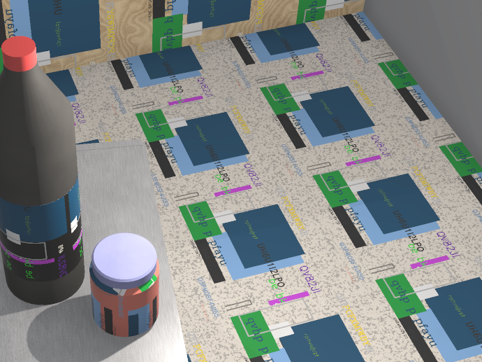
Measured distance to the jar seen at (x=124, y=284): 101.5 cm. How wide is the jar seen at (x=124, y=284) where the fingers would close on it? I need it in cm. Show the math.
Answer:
Depth = 101.5 cm (from the question)
Edges: (90, 284), (158, 284)
Apparent size = 158 − 90 = 68 px
Focal length ≈ 1000 px
True size = depth × apparent size ÷ focal length = 101.5 × 68 ÷ 1000 = 6.9 cm
